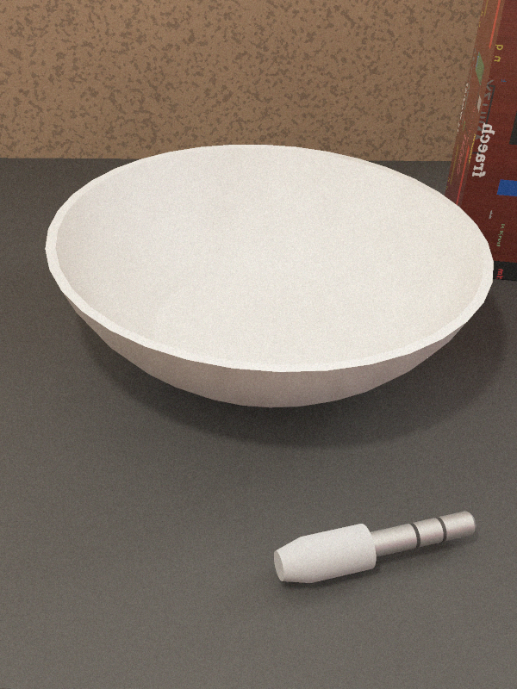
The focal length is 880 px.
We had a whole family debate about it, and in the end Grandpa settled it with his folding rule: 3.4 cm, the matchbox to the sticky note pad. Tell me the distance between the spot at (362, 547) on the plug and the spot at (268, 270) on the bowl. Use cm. That's roughly 13.8 cm.
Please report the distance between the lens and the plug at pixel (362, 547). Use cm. Roughly 21.4 cm.
